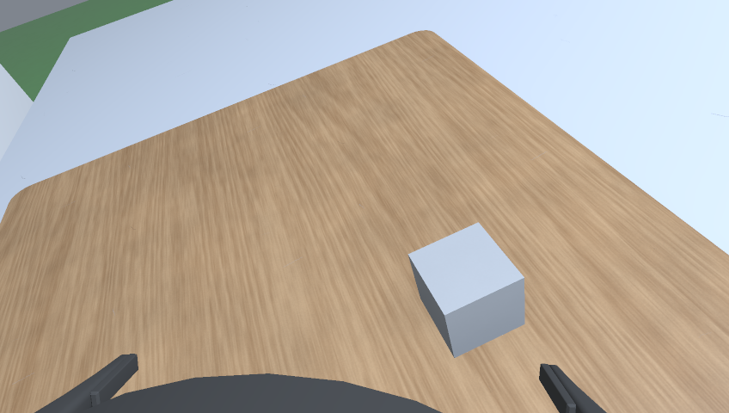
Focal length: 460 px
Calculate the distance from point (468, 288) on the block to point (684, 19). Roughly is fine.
0.34 meters.
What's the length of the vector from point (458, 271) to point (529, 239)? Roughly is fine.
0.07 meters.
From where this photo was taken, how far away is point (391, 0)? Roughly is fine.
0.56 meters.
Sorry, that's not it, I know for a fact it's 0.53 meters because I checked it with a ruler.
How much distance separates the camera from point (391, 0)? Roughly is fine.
0.53 meters.
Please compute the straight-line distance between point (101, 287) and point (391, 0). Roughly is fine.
0.42 meters.
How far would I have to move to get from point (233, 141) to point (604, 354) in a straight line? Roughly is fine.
0.31 meters.
